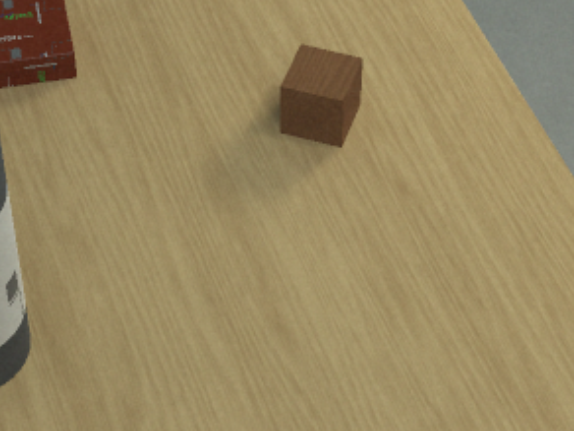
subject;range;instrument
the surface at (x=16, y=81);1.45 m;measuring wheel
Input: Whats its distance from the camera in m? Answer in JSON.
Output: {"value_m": 1.45}
